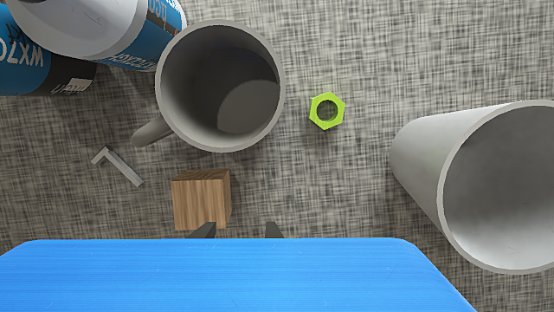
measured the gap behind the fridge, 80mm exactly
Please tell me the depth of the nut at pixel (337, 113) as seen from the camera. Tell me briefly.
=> Roughly 254mm from the viewpoint.
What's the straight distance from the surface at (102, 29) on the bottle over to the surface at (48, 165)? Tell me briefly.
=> ~170mm
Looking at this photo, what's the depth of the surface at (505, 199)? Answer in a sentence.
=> I'd estimate 221mm.
